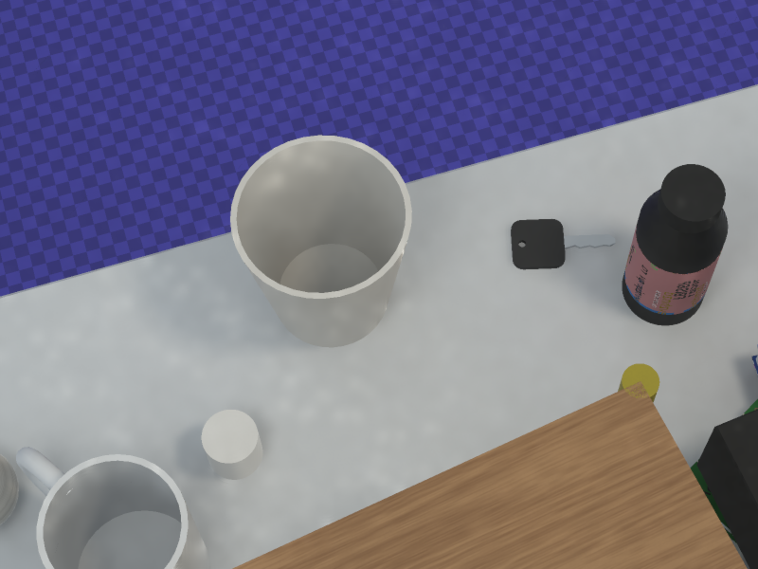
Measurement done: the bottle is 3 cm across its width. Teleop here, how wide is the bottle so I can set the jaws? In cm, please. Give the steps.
True size ≈ 3.0 cm (as stated)
There's nothing to calculate: the width is 3.0 cm.
